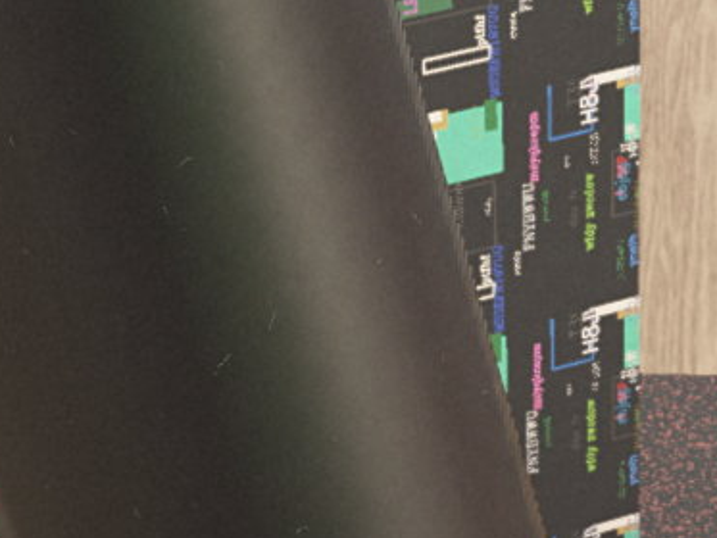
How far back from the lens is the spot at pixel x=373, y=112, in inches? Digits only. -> 18.2
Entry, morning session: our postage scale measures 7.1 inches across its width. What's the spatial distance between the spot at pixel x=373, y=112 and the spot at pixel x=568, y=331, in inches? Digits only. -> 15.9
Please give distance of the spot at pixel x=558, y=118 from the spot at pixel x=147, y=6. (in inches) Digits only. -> 15.9
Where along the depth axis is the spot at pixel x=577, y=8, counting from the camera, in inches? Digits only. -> 32.4
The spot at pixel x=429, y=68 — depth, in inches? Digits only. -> 32.1
